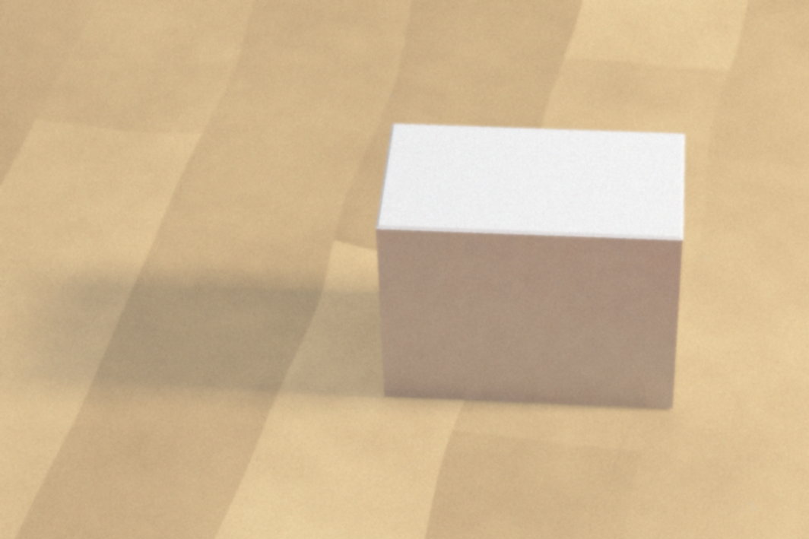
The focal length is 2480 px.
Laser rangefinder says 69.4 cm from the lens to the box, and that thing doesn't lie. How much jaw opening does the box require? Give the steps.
Distance from the camera = 69.4 cm, as given
Endpoints: (377, 260), (681, 271)
Apparent span = √((681 − 377)² + (271 − 260)²) = 304 px
True span = distance from the camera × apparent span / focal length = 69.4 × 304 / 2480 = 8.5 cm
